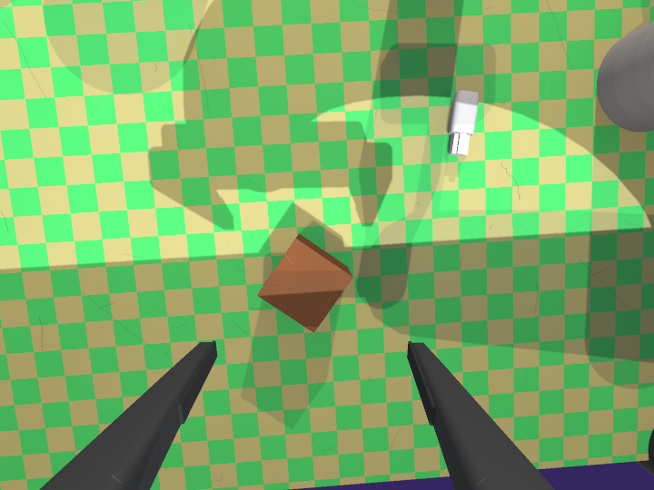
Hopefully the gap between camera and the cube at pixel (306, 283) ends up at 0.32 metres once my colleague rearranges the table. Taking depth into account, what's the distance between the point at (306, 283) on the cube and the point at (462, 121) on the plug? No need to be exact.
0.16 metres

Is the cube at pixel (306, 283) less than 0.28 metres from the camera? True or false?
true

